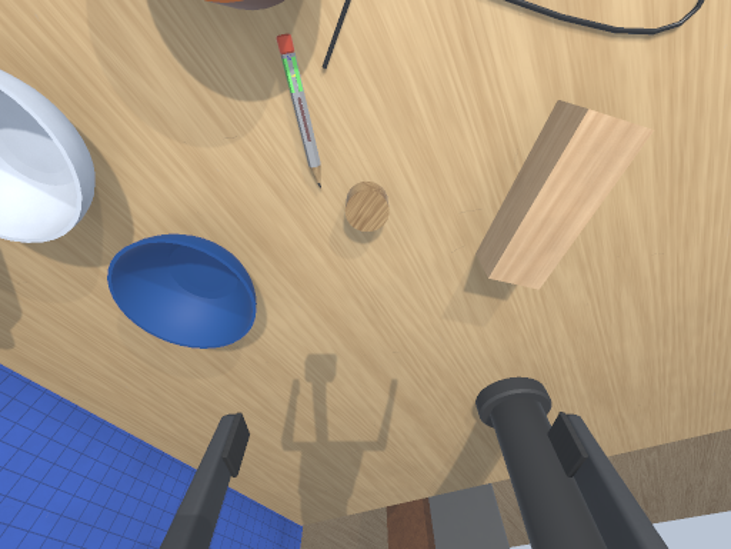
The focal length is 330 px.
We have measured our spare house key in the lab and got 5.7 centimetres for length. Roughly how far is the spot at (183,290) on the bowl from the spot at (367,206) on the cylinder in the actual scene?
20.3 centimetres
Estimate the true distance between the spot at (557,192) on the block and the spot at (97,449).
61.6 centimetres
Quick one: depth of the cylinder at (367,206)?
25.2 centimetres
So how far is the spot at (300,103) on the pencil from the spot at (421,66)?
8.4 centimetres
